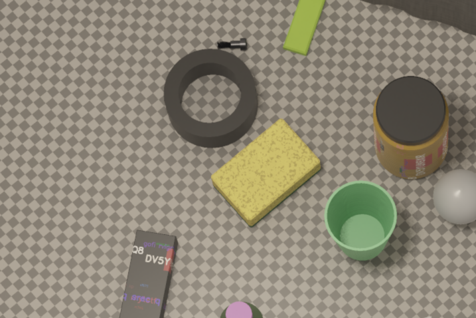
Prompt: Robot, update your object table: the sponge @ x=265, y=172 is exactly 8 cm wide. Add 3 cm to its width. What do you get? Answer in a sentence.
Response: That would be 11 cm.

